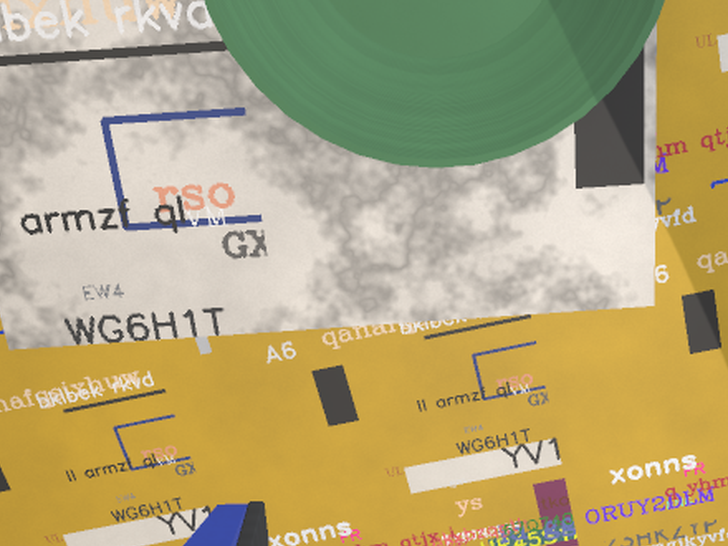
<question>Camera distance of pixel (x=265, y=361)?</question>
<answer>42.9cm.</answer>
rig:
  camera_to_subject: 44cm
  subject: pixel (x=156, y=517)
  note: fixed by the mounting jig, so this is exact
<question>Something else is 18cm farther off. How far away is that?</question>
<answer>62cm.</answer>
